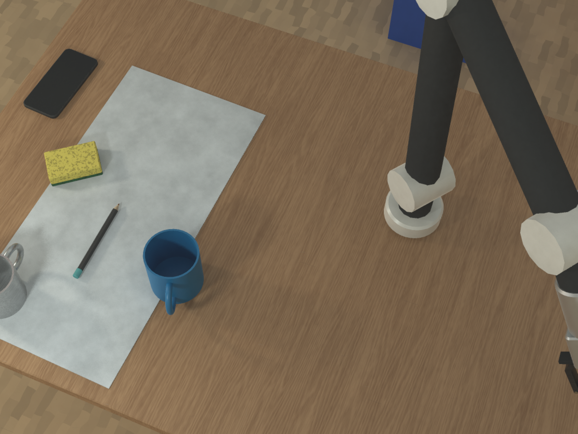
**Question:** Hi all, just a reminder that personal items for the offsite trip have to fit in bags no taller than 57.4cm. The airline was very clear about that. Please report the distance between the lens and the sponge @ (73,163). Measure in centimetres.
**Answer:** Around 145.4 cm.

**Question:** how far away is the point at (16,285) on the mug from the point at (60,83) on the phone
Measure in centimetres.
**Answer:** Approximately 43 cm.

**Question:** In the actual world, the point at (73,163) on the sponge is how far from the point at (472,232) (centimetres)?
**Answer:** It comes to 68 cm.

